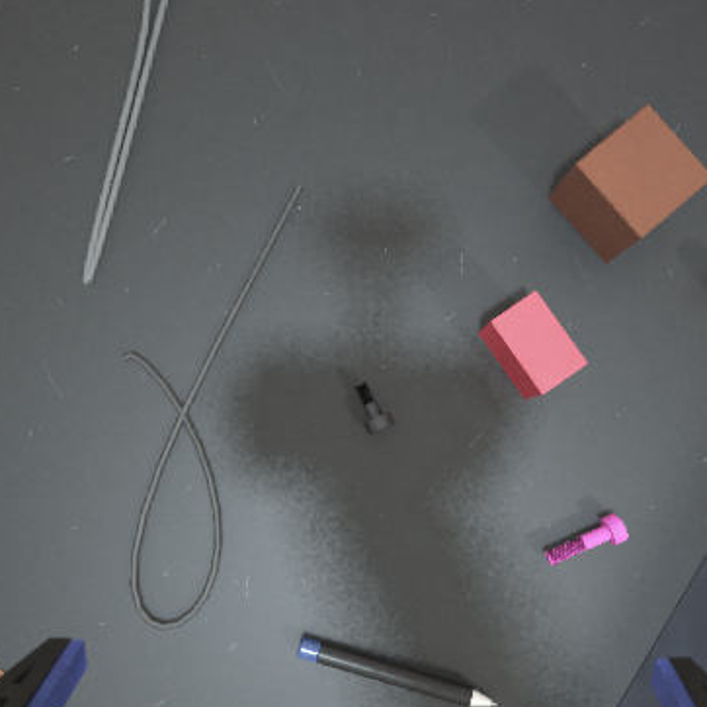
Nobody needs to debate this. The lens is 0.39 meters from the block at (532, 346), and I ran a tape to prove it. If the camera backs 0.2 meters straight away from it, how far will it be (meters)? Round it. 0.59 meters
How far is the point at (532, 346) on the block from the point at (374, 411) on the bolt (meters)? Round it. 0.1 meters
